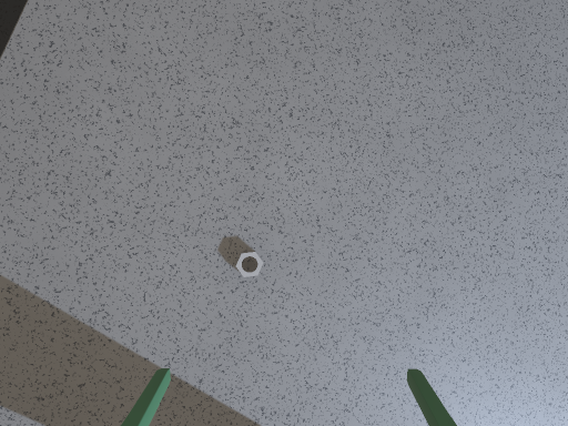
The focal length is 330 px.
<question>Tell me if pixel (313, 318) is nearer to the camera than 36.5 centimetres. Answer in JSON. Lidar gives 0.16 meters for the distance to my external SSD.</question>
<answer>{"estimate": true}</answer>
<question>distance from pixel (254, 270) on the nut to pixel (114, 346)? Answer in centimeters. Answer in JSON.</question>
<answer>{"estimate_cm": 12.2}</answer>
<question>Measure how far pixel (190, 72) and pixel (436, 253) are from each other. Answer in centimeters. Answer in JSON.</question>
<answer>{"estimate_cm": 26.7}</answer>
